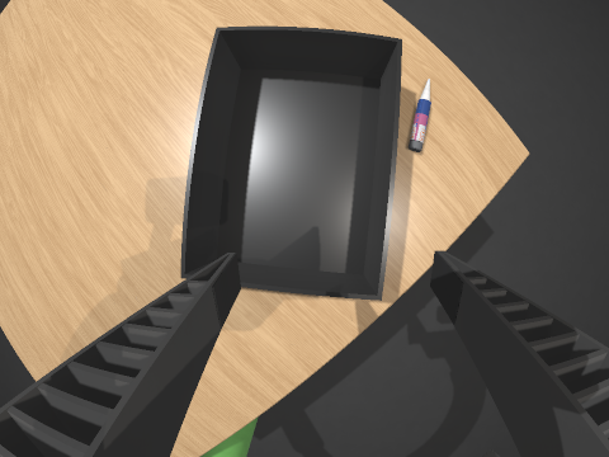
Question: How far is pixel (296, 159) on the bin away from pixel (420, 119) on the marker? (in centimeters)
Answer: 14 cm.

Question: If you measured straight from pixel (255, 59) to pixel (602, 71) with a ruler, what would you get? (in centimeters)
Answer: 170.2 cm.

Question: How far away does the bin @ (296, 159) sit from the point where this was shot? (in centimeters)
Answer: 31.5 cm.

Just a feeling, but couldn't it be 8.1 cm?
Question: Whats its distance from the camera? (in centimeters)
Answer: 31.5 cm.

